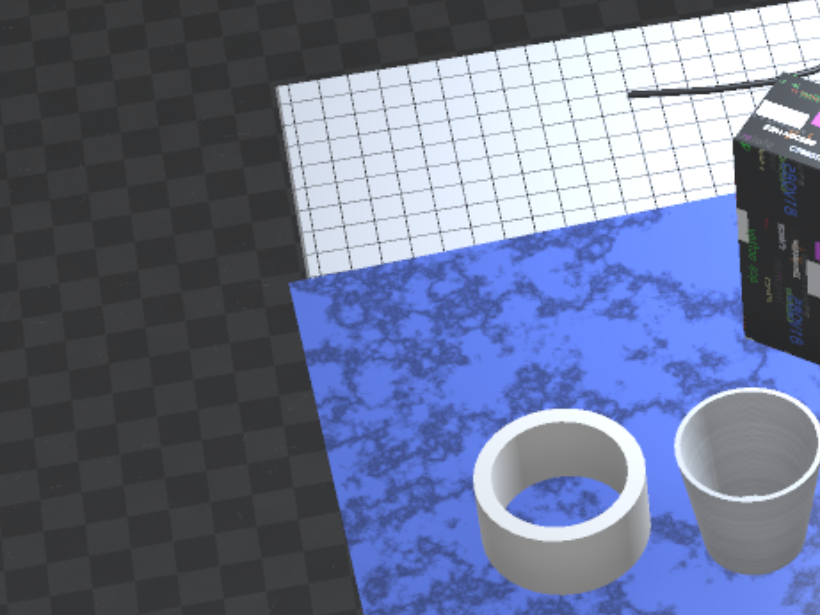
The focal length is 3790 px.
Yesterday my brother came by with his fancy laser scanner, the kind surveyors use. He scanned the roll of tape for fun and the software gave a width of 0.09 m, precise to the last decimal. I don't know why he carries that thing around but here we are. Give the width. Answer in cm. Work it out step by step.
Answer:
Actual size ≈ 9.0 cm (as stated)
No estimate is needed, so the answer is 9.0 cm.
